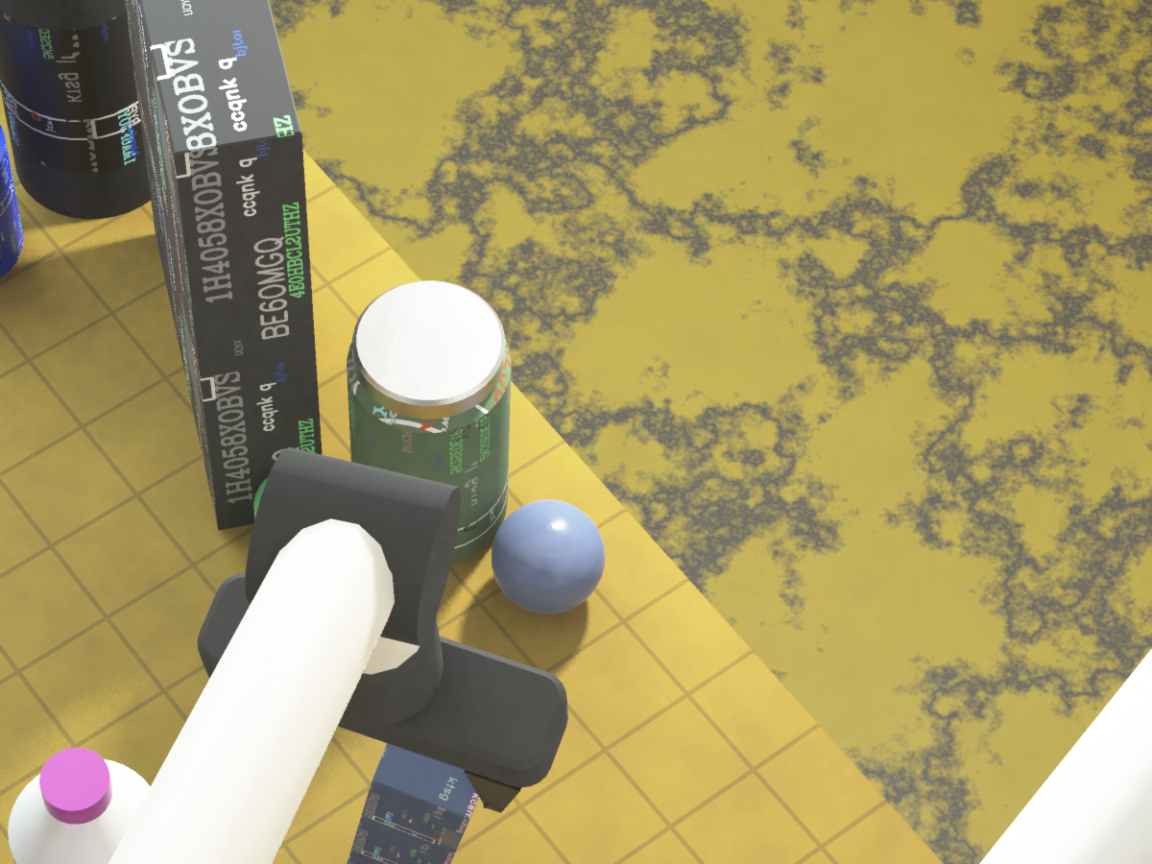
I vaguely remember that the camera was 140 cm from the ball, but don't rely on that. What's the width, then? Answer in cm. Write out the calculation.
Distance from the camera ≈ 154.8 cm
Opposite edges: (492, 557), (604, 557)
Span in the image = 604 - 492 = 112 px
Focal length ≈ 3170 px
Physical span = distance from the camera * span in the image / focal length = 154.8 * 112 / 3170 = 5.5 cm
